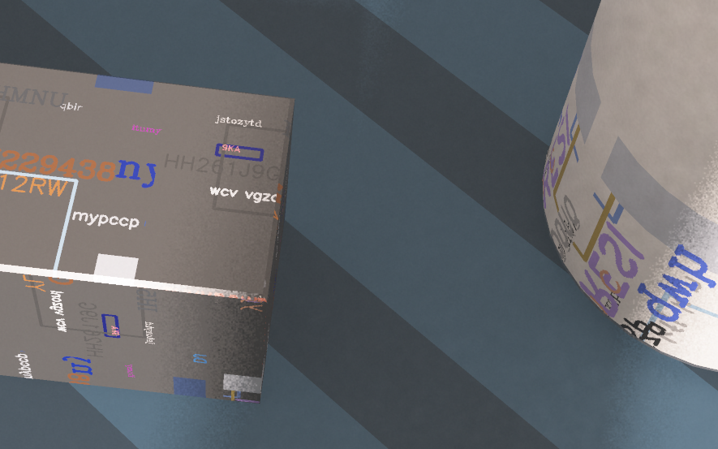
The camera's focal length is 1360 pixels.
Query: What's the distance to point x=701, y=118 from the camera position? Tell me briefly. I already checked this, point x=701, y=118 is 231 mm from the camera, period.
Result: It's 231 mm, as stated.
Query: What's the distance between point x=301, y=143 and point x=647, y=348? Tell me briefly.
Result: I get 90 mm.
